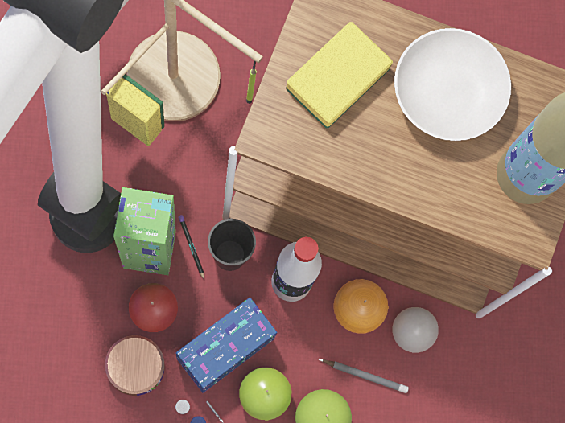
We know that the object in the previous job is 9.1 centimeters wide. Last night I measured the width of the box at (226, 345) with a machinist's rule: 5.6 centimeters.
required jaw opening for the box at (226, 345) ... 5.6 centimeters
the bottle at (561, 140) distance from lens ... 100.3 centimeters
